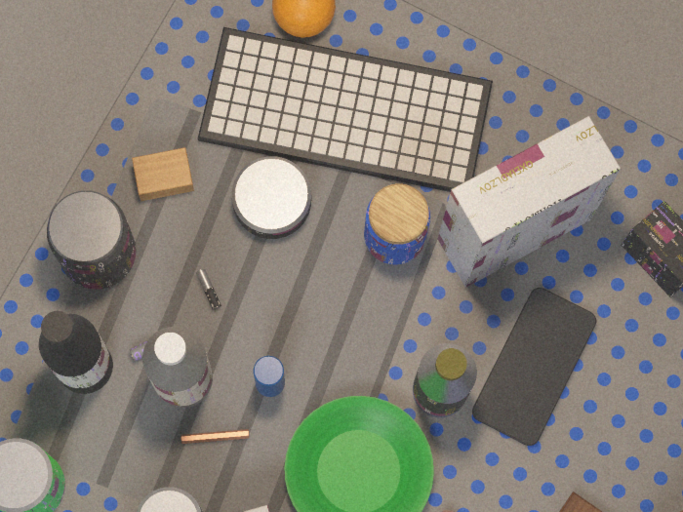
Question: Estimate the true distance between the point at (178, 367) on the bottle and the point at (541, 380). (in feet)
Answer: roughly 1.3 feet

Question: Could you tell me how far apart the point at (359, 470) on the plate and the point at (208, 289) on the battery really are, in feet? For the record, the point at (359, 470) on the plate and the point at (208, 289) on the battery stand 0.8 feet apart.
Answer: 0.8 feet

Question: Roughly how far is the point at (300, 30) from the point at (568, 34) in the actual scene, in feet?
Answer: roughly 3.6 feet

